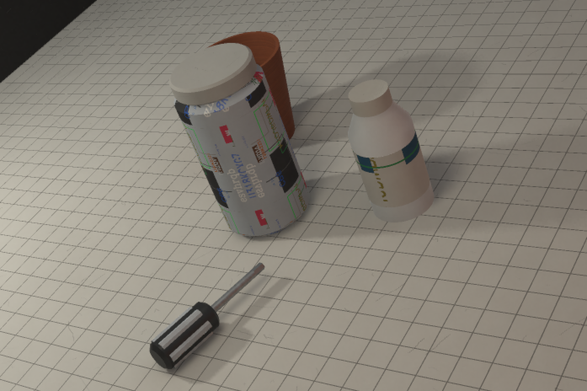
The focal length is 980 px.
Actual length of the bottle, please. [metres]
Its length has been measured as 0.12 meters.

0.12 meters

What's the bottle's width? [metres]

0.051 meters

